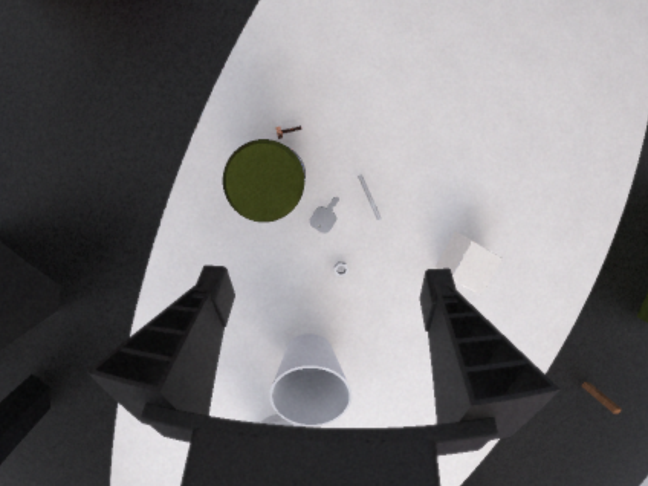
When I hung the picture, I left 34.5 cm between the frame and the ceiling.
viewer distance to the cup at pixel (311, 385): 44.2 cm
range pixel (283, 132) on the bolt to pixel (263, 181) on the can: 11.2 cm
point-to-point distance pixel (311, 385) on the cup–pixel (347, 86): 38.1 cm
